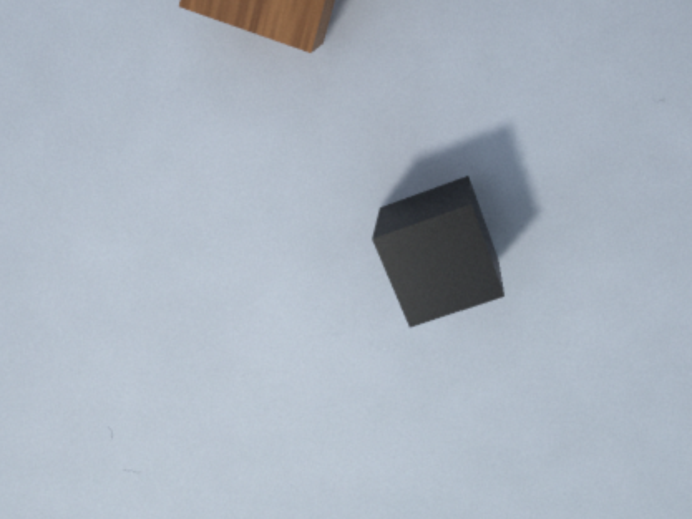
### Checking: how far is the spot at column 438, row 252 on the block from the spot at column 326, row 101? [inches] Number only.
2.5

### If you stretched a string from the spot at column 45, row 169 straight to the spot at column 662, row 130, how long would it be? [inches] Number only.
8.3

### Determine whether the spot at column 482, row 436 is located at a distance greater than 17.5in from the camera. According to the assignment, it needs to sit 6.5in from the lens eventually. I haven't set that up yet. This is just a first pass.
no

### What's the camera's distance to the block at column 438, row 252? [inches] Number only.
9.6

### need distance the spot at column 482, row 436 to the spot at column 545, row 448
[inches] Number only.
1

